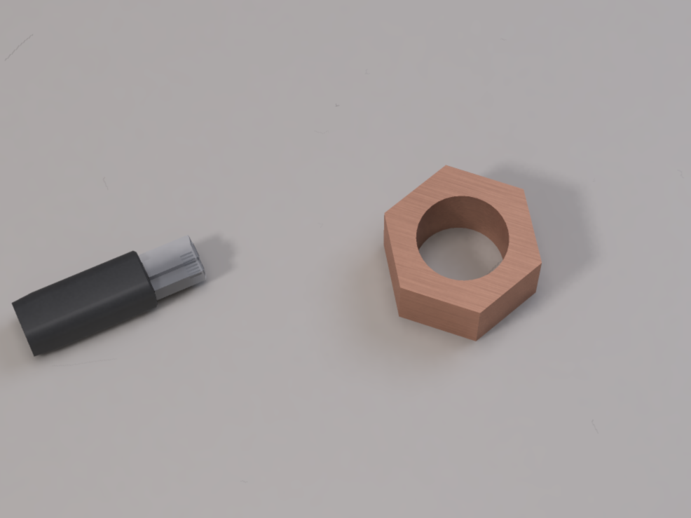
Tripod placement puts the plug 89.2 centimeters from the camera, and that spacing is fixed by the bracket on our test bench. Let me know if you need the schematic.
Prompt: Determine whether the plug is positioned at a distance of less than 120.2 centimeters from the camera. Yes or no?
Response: yes

